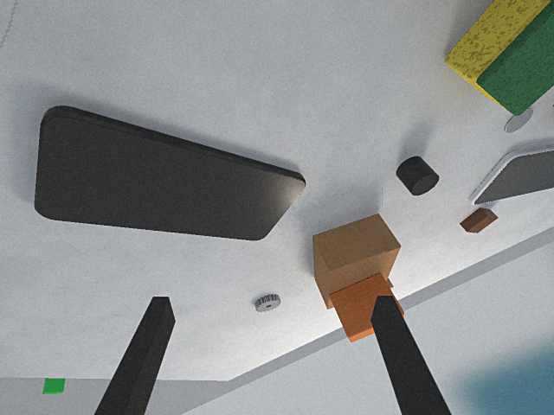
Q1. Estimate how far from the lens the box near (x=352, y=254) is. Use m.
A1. 0.273 meters

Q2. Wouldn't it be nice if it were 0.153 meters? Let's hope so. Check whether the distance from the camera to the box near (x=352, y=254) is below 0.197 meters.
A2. no

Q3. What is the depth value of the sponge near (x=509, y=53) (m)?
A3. 0.15 meters

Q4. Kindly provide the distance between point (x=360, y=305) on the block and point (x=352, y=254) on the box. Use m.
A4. 0.059 meters

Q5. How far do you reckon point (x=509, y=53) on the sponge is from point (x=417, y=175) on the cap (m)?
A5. 0.1 meters

